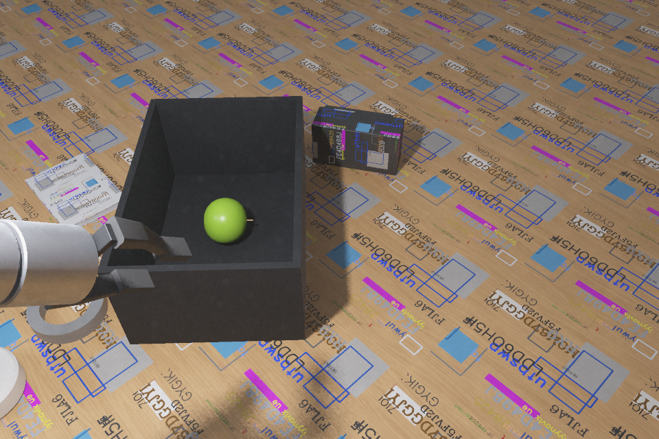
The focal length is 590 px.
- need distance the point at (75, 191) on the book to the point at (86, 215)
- Around 72 mm.
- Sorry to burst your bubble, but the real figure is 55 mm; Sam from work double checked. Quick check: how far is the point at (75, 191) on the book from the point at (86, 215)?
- 55 mm, as you mentioned.
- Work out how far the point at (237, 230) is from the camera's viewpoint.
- It's 747 mm away.
